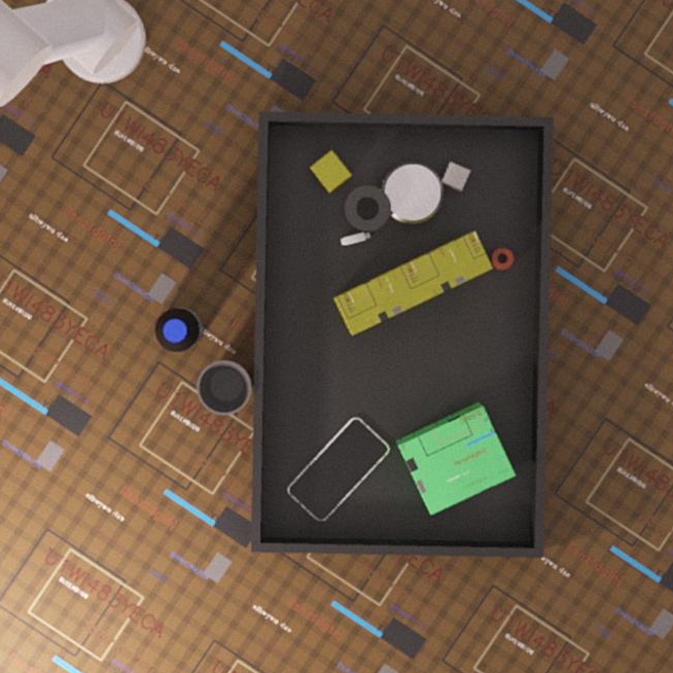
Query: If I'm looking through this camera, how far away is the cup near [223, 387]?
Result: 9.6ft.
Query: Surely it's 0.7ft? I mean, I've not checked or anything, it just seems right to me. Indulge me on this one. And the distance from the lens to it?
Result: 9.6ft.
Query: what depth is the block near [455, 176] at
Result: 9.5ft.
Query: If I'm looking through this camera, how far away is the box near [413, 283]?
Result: 9.1ft.
